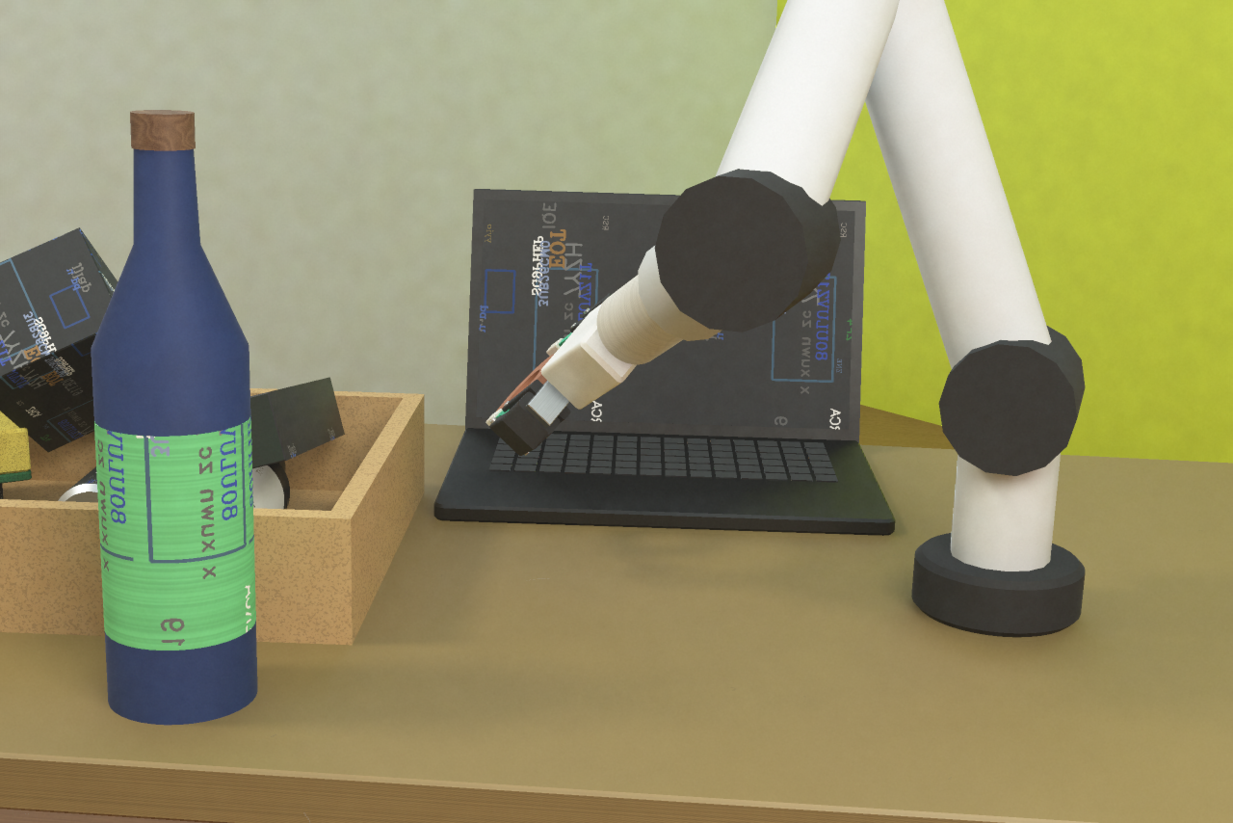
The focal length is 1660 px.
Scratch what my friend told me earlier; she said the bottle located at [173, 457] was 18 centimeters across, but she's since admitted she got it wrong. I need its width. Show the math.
Distance from the camera: about 81.6 cm
Opposite edges: (94, 419), (249, 414)
Apparent size = sqrt((249 - 94)^2 + (419 - 414)^2) = 155 px
Physical size = distance from the camera * apparent size / focal length = 81.6 * 155 / 1660 = 7.6 cm
